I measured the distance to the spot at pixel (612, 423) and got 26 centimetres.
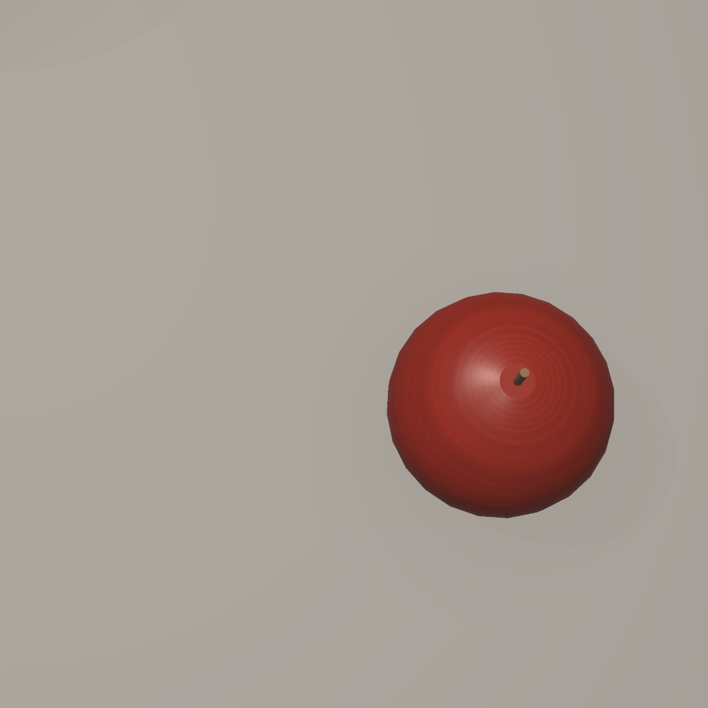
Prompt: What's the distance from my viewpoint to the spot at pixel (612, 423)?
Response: 26 centimetres

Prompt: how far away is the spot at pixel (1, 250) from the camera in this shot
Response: 31.9 centimetres

